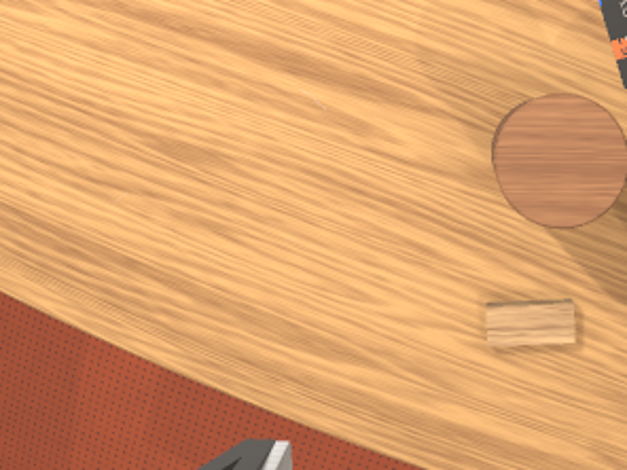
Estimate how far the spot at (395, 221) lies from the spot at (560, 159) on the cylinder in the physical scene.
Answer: roughly 11.9cm
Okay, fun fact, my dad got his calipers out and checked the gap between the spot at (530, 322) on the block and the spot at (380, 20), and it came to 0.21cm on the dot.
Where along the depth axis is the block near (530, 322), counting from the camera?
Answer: roughly 39.2cm
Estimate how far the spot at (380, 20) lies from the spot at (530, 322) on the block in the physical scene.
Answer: 0.21cm can't be right. It looks like about 17.1cm.
